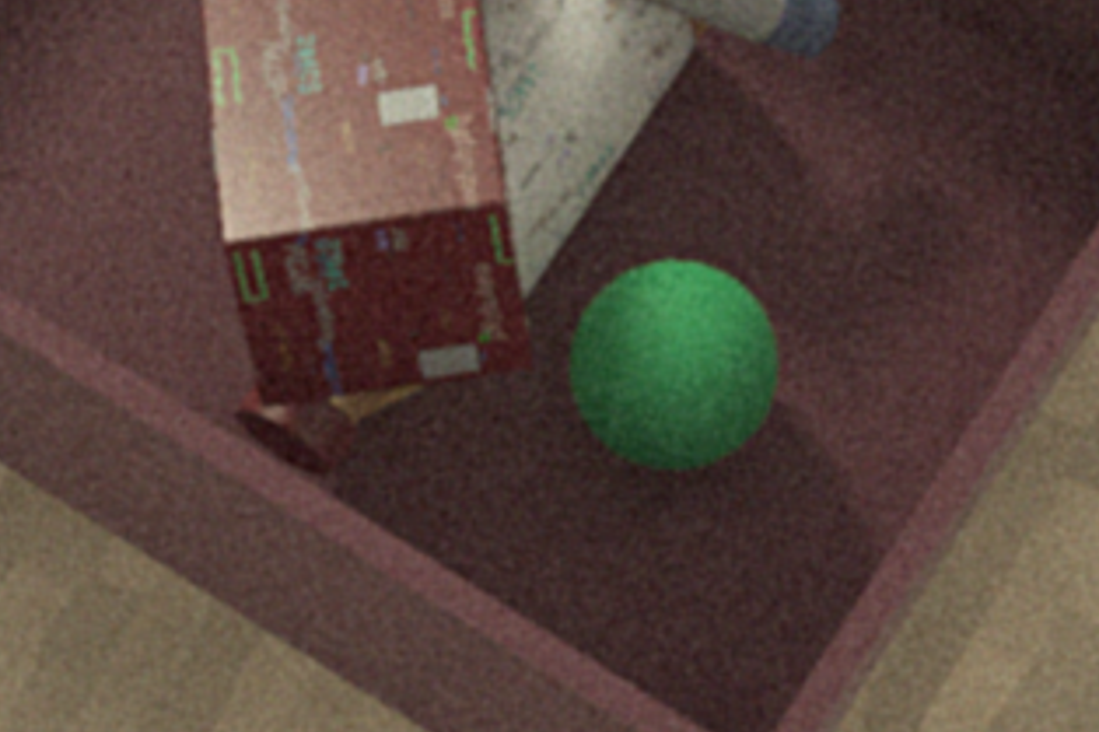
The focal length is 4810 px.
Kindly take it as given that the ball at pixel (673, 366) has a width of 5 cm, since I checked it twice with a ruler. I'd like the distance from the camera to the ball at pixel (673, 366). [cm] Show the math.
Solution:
Actual size = 5.0 cm (given)
Opposite edges: (572, 366), (775, 366)
Apparent size = 775 − 572 = 203 px
Depth = focal length × actual size ÷ apparent size = 4810 × 5.0 ÷ 203 = 118.5 cm
